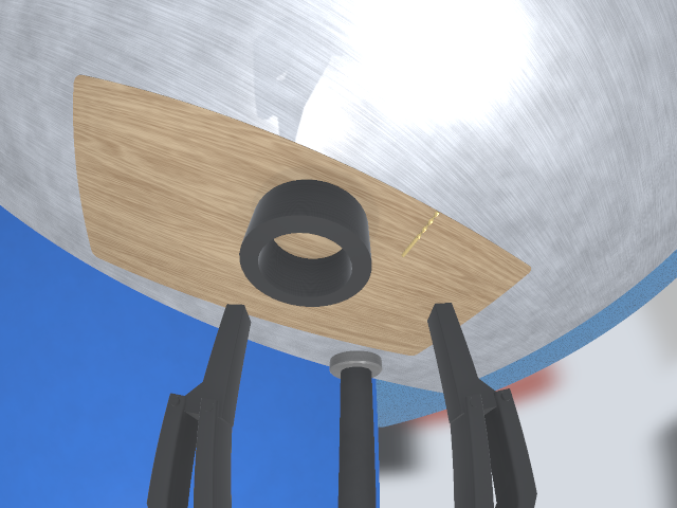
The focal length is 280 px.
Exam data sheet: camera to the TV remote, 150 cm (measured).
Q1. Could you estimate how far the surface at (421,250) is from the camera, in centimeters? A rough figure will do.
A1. 28

